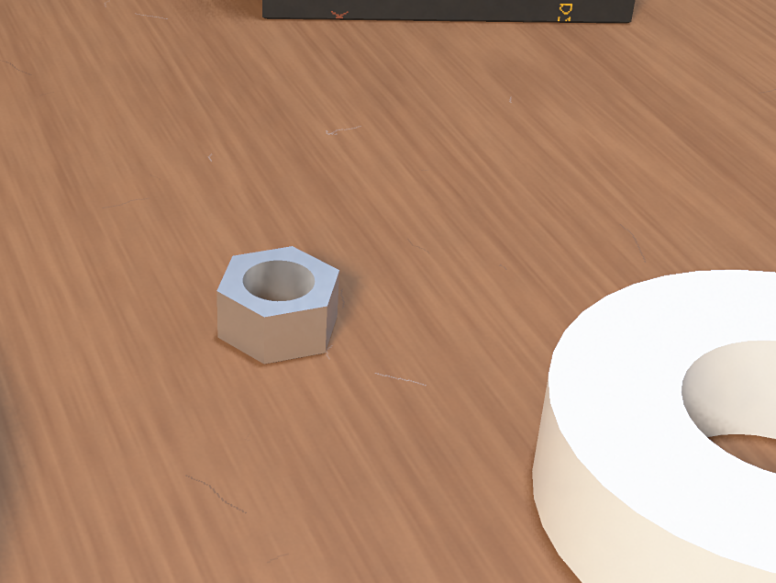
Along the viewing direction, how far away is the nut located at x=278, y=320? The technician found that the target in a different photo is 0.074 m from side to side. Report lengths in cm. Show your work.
Real size ≈ 2.0 cm
Endpoints: (218, 306), (337, 303)
Apparent size = √((337 − 218)² + (306 − 303)²) = 119 px
Focal length ≈ 1400 px
Depth = focal length × real size ÷ apparent size = 1400 × 2.0 ÷ 119 = 23.5 cm
